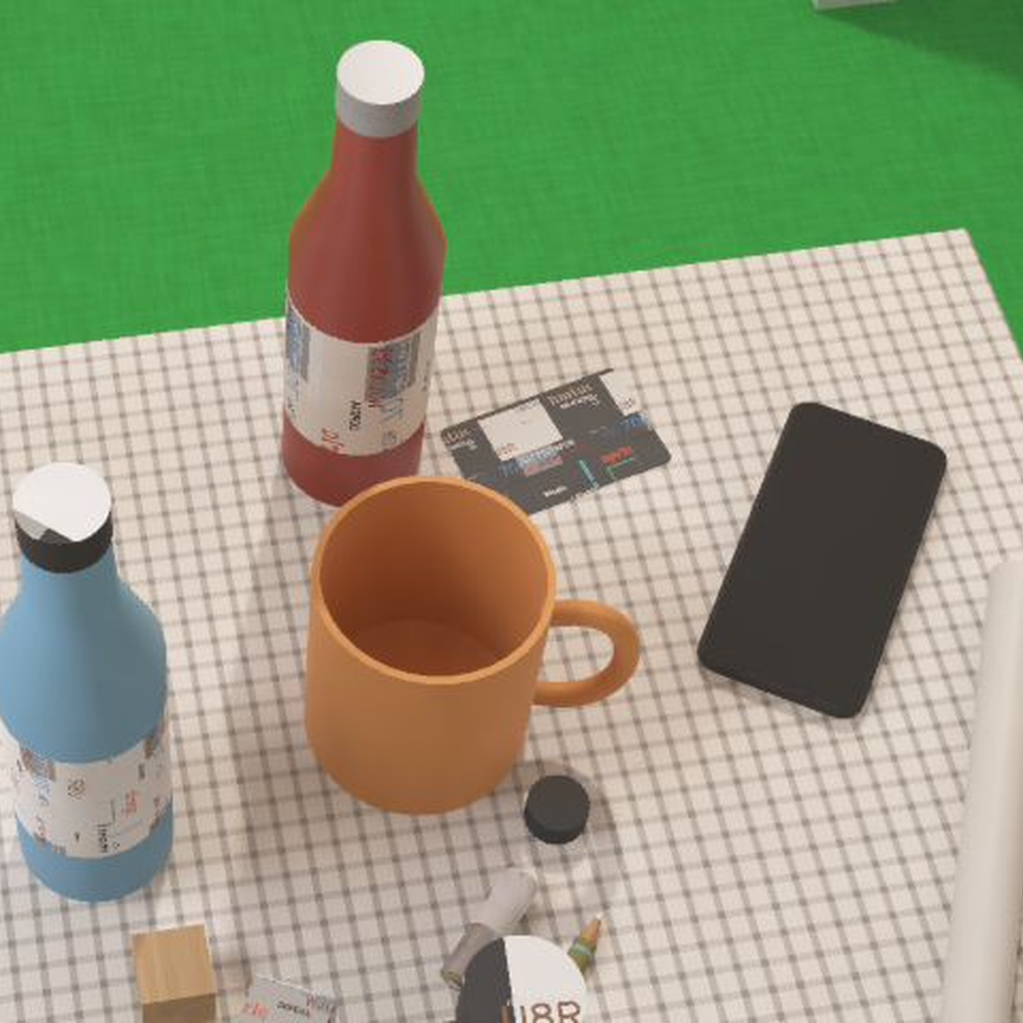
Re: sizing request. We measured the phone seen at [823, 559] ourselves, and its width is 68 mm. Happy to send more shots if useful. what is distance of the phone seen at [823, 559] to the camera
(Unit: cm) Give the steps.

Physical size = 6.8 cm, as given
Opposite edges: (744, 528), (903, 587)
Size in the image = √((903 - 744)² + (587 - 528)²) = 170 px
Focal length ≈ 2380 px
Depth = focal length · physical size / size in the image = 2380 · 6.8 / 170 = 95.2 cm
